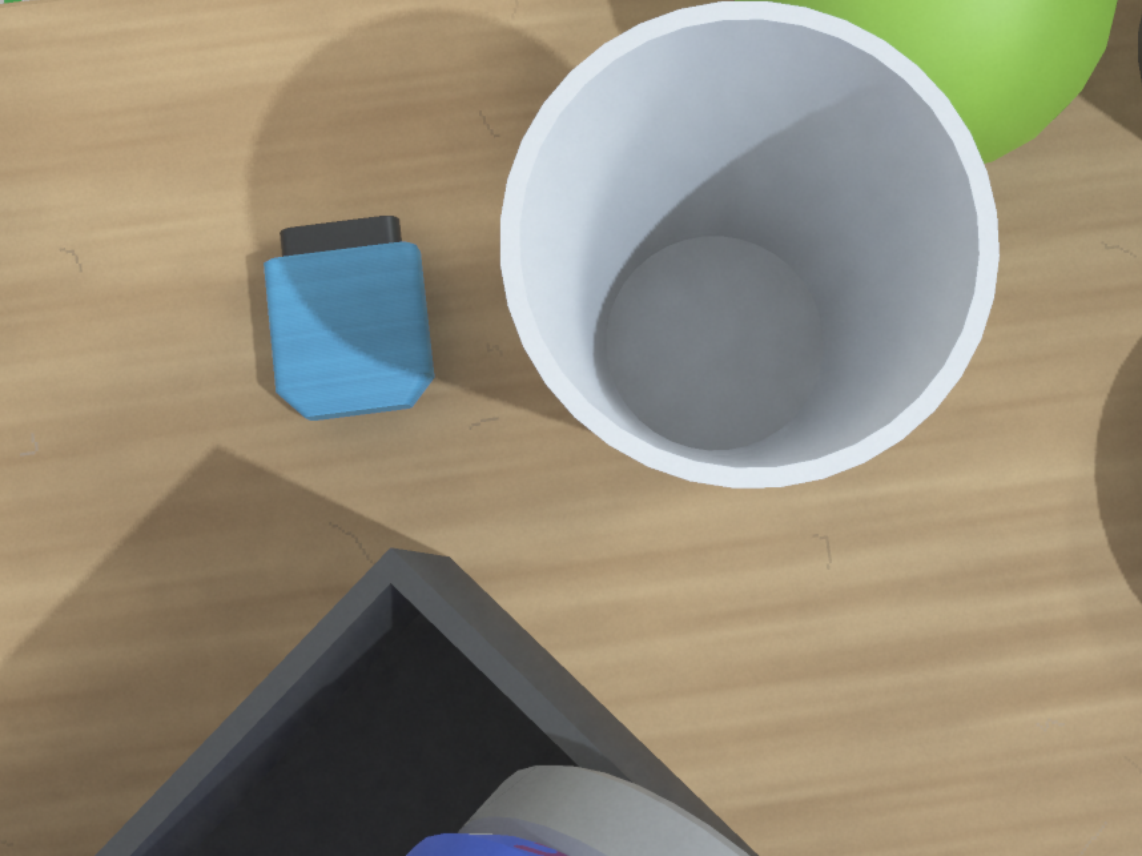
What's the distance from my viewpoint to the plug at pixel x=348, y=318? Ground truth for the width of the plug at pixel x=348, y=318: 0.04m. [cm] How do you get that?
Actual span ~ 4.0 cm (as stated)
Opposite edges: (271, 326), (426, 309)
Apparent span = sqrt((426 - 271)**2 + (326 - 309)**2) = 156 px
Focal length ~ 1430 px
Distance = focal length * actual span / apparent span = 1430 * 4.0 / 156 = 36.7 cm
